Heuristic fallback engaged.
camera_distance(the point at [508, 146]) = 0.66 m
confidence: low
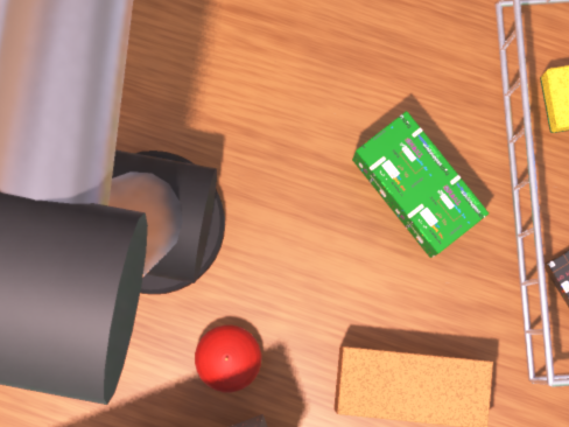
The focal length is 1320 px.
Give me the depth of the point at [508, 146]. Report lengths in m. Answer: 1.343
